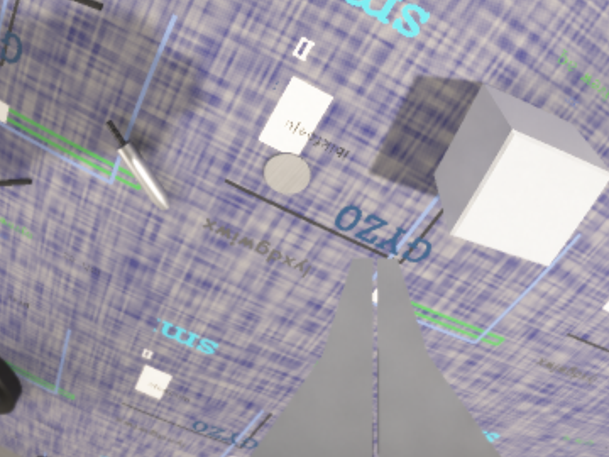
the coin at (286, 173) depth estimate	25.1 centimetres
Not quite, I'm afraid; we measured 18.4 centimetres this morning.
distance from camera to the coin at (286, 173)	18.4 centimetres
